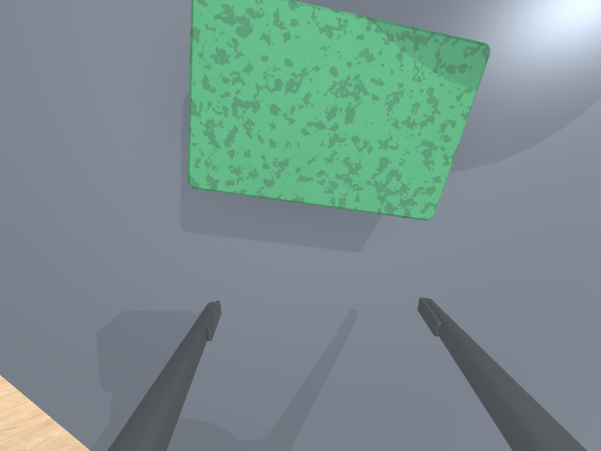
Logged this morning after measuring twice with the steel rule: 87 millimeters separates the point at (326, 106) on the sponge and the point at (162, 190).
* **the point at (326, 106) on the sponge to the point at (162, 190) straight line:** 87 millimeters
